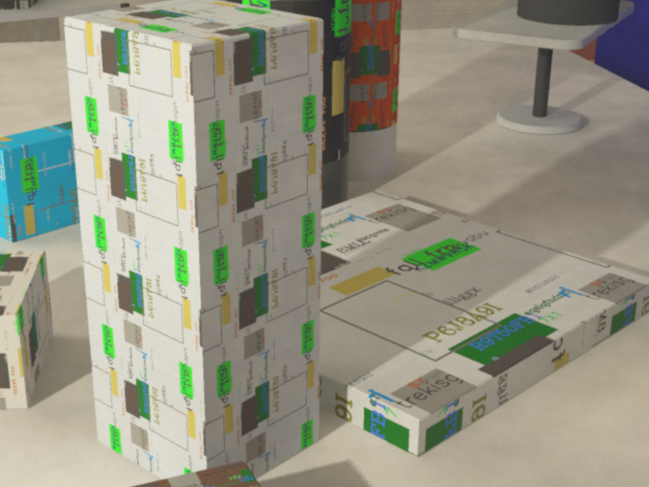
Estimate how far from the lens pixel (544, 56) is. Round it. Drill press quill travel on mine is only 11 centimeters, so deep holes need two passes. 97 centimeters.
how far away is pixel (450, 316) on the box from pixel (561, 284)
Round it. 8 centimeters.
